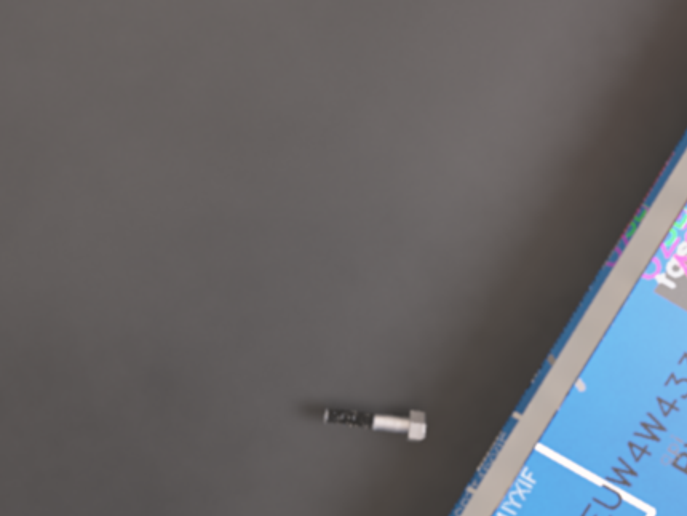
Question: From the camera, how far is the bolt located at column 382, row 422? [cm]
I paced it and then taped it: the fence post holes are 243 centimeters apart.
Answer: 17.1

